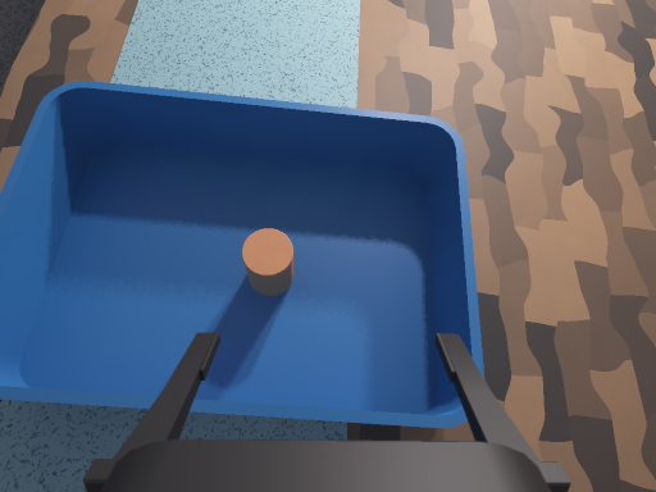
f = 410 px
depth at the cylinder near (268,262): 25 centimetres
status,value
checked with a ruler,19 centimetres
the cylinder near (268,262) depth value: 19 centimetres
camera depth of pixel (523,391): 21 centimetres
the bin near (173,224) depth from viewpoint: 23 centimetres
